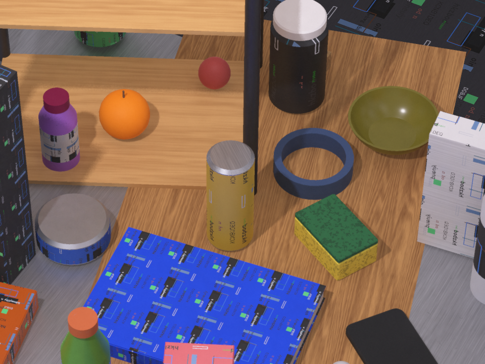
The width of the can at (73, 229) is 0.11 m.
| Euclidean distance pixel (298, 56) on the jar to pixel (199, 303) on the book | 0.44 m |
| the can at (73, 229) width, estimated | 0.11 m |
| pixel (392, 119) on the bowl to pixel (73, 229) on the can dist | 0.56 m |
